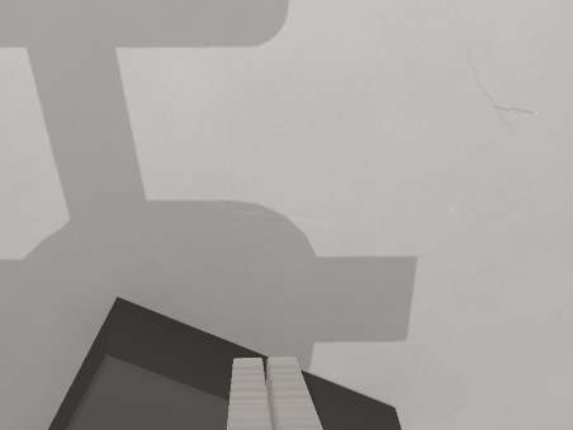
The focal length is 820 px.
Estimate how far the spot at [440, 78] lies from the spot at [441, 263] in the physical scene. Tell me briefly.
Roughly 1.7 in in a straight line.
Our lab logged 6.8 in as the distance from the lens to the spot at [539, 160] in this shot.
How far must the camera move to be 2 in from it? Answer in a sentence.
Going by the figure you gave, it's 4.8 in.
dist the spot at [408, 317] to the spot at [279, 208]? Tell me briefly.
Straight line: 1.6 in.
